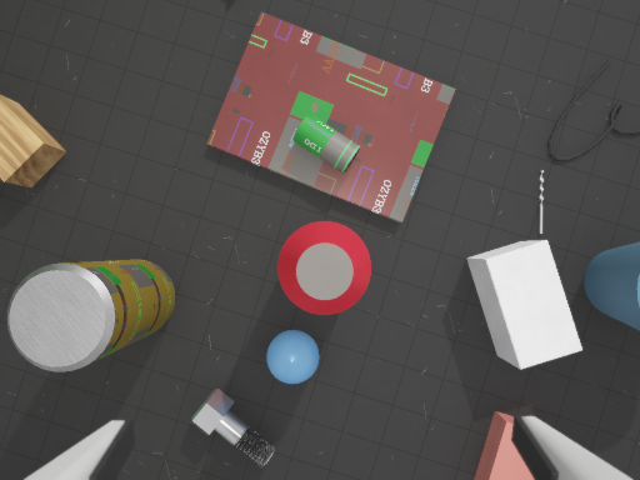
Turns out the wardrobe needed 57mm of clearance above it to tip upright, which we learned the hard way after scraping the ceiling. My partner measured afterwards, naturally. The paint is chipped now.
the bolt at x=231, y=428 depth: 368mm
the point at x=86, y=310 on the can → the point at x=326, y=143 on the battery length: 208mm
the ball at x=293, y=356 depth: 352mm
